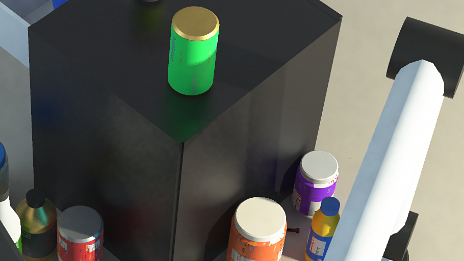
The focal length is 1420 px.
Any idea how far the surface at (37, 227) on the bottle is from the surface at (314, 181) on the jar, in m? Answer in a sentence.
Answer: I'd say 0.46 m.
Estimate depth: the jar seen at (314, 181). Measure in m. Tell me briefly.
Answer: About 2.34 m from the camera.
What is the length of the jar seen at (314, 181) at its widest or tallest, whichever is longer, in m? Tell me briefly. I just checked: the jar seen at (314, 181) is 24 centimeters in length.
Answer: 0.24 m end to end.
